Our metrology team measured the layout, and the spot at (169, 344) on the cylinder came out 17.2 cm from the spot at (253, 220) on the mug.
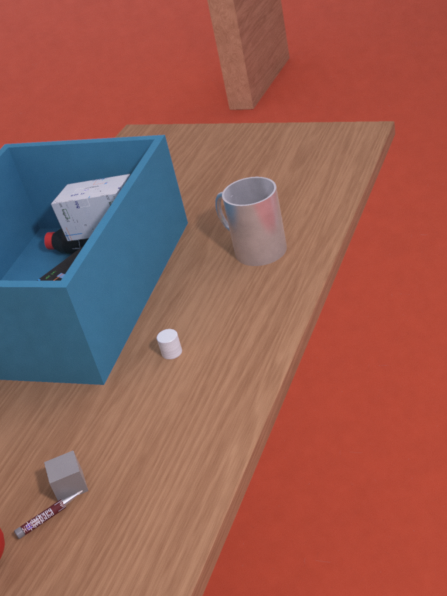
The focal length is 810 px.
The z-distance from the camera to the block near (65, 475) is 68 cm.
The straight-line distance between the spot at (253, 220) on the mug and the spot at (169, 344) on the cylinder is 17.2 cm.
